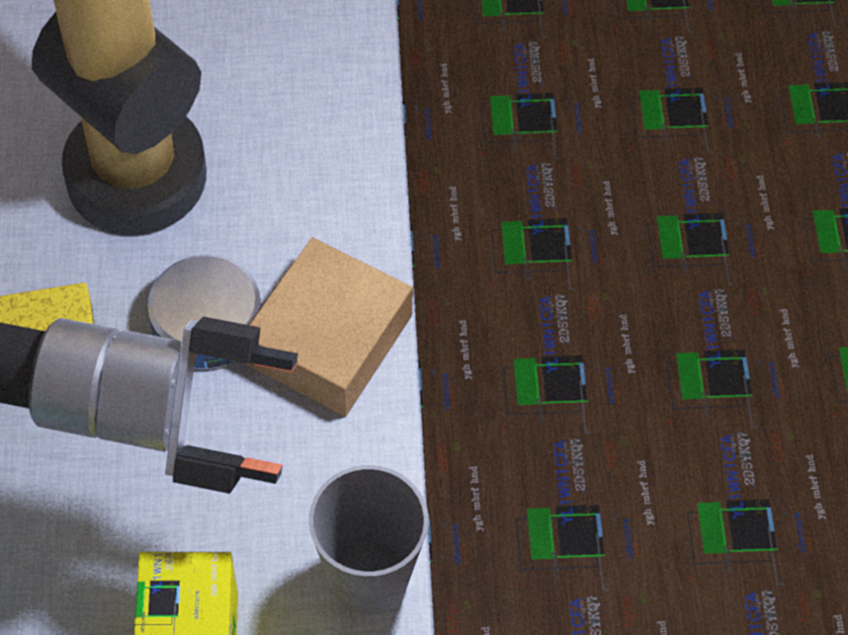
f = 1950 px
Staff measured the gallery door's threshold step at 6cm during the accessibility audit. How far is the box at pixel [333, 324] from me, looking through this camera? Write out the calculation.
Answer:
Actual size ≈ 9.6 cm
Opposite edges: (271, 295), (386, 355)
Size in the image = √((386 − 271)² + (355 − 295)²) = 130 px
Distance = focal length × actual size ÷ size in the image = 1950 × 9.6 ÷ 130 = 144.0 cm
